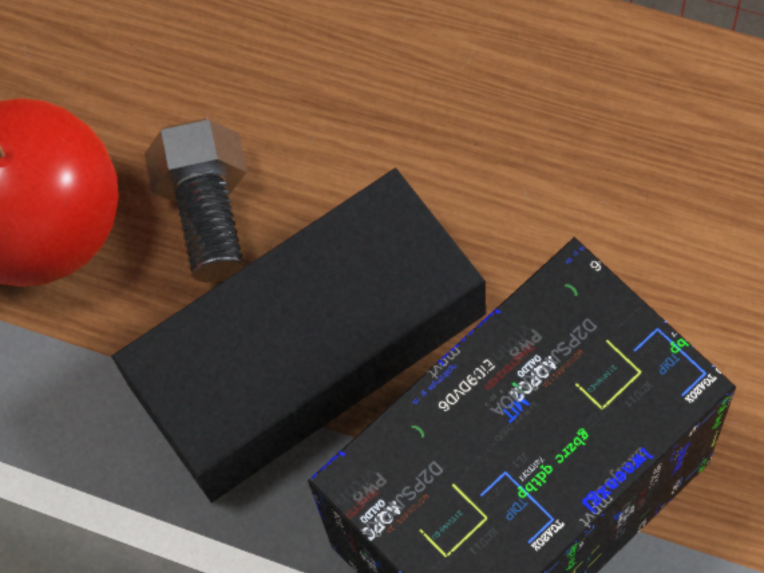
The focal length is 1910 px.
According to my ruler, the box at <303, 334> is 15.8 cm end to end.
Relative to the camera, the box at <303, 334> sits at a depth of 85.8 cm.
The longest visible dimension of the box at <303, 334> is 15.8 cm.
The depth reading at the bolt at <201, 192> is 89.8 cm.
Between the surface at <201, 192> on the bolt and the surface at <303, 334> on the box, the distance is 9.4 cm.
